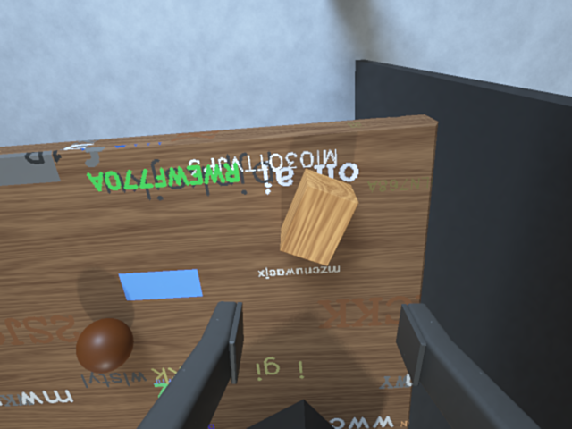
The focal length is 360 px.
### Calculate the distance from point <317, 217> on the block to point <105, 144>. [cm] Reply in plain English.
The vector from point <317, 217> on the block to point <105, 144> has a length of 15 cm.

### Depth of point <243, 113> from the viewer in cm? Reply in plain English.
The camera is separated from point <243, 113> by 86.7 cm.

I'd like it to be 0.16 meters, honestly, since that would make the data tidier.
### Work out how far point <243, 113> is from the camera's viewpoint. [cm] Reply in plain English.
The distance from the camera to point <243, 113> is 86.7 cm.

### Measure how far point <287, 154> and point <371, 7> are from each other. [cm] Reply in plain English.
The vector from point <287, 154> to point <371, 7> has a length of 69.5 cm.

